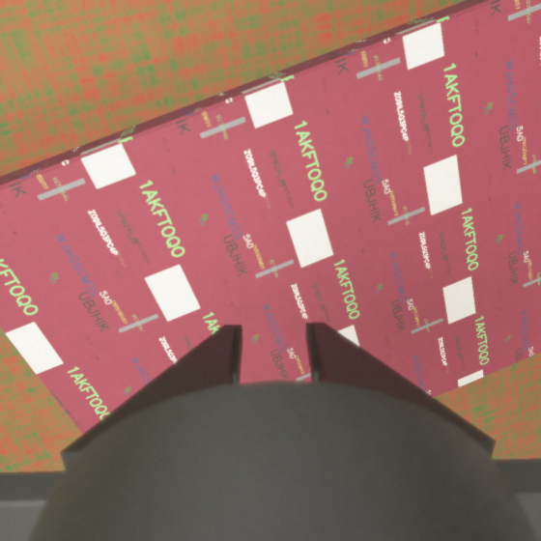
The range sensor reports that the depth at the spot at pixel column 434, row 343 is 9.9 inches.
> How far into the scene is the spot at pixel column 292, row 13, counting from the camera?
7.7 inches
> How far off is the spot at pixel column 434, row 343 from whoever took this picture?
9.9 inches
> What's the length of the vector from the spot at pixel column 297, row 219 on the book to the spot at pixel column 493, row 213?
4 inches
